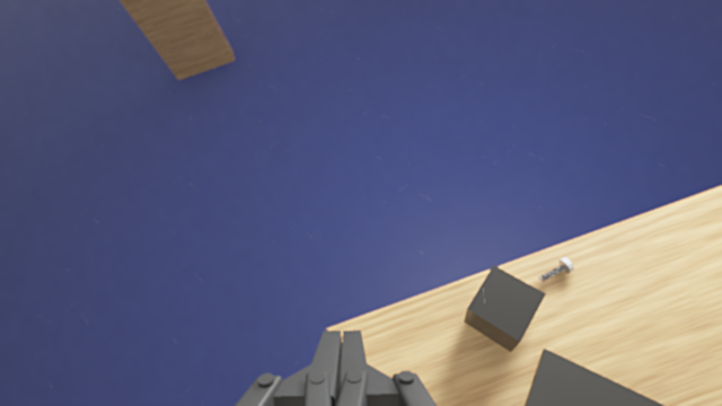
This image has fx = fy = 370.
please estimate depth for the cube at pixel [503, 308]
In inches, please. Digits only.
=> 8
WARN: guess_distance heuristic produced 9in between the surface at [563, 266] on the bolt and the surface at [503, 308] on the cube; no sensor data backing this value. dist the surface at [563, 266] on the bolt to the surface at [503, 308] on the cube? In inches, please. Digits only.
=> 2
